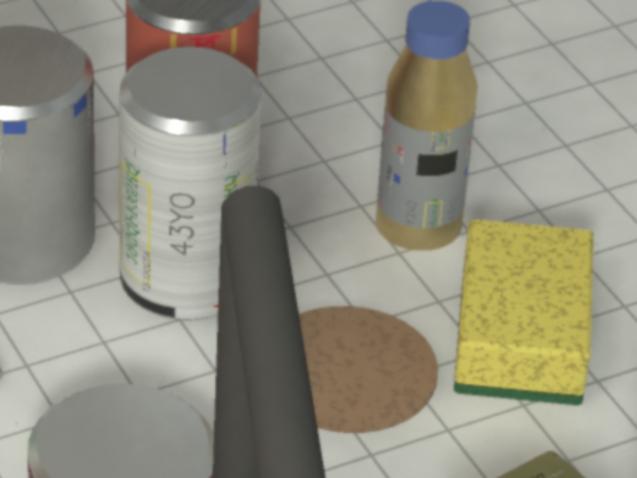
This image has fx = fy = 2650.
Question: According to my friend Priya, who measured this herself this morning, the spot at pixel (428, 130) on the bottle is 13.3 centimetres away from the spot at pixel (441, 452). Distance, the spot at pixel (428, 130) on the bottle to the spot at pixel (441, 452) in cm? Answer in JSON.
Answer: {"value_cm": 13.3}

